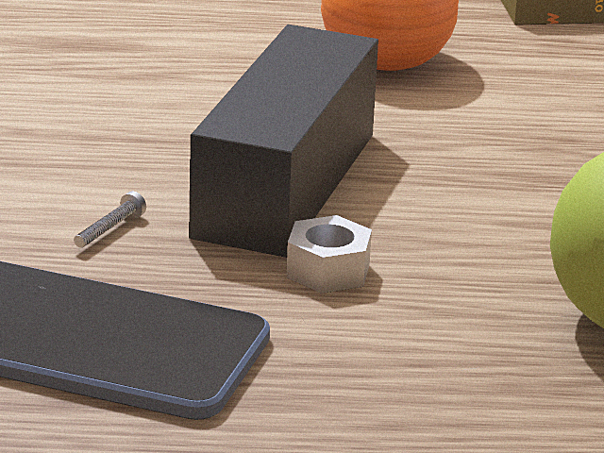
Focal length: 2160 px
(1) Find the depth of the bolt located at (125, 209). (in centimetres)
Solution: 92.1 cm.
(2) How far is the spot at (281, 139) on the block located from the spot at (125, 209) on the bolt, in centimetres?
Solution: 7.8 cm.
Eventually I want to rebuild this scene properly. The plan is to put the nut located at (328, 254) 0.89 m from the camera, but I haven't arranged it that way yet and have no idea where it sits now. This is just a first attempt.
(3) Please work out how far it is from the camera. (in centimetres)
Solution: 87.3 cm.
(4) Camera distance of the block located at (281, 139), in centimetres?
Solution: 89.1 cm.
